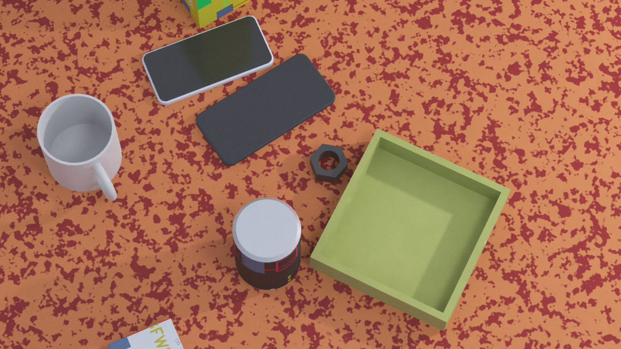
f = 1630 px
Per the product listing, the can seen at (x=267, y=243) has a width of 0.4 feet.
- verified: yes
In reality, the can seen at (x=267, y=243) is 0.4 feet wide.
